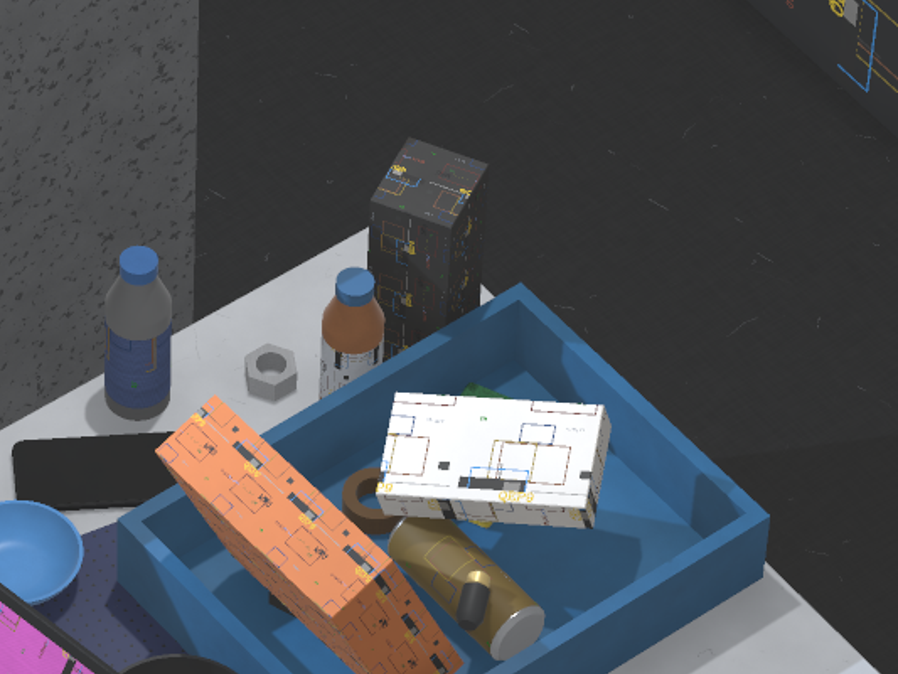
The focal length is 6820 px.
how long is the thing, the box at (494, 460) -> It measures roughly 17 cm.
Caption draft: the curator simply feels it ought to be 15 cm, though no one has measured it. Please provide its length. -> 17 cm.
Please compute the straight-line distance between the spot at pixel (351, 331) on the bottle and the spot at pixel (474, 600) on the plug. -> Approximately 26 cm.
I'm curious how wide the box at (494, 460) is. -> About 9 cm across.
